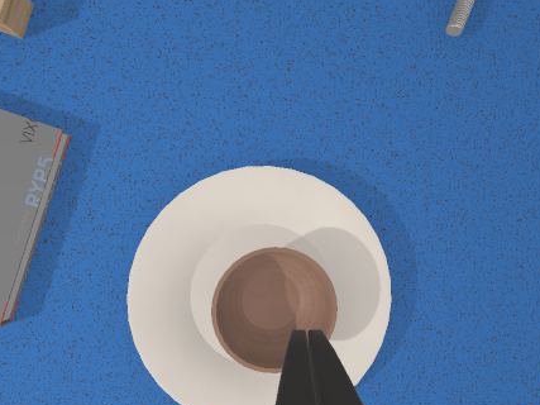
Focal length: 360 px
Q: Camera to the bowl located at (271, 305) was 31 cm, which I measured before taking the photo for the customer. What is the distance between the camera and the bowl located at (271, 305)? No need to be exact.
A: 31 cm.
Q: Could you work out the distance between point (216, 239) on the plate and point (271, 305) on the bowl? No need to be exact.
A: ~8 cm.
